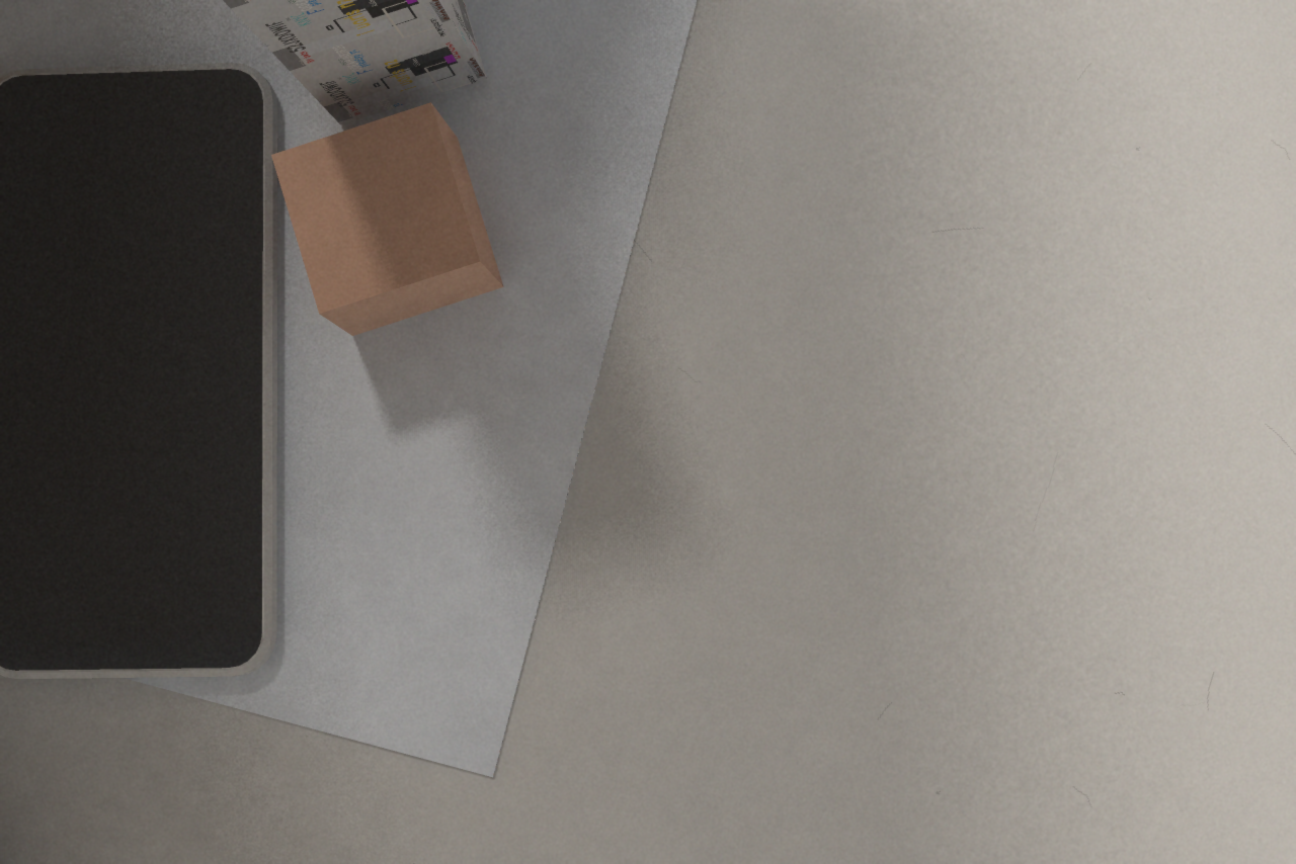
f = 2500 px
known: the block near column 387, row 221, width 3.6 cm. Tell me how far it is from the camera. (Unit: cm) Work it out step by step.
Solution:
Physical size = 3.6 cm (your figure)
Edge pixels: (300, 248), (474, 192)
Size in the image = √((474 − 300)² + (248 − 192)²) = 183 px
Distance from the camera = focal length × physical size ÷ size in the image = 2500 × 3.6 ÷ 183 = 49.2 cm
